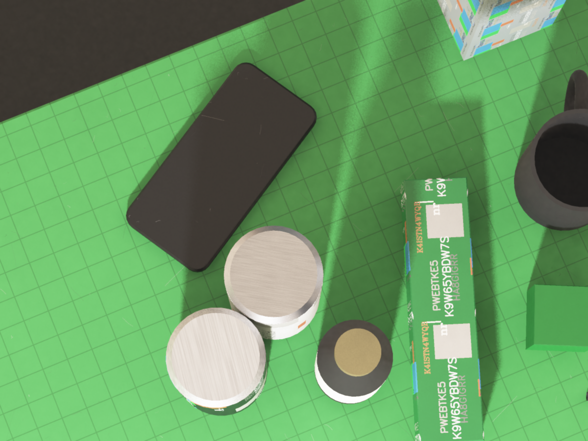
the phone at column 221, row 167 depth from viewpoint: 131.1 centimeters
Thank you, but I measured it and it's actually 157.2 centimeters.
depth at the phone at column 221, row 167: 157.2 centimeters
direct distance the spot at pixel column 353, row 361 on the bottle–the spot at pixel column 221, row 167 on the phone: 27.4 centimeters
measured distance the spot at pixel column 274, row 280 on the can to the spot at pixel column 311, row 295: 3.2 centimeters
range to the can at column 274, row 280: 141.9 centimeters
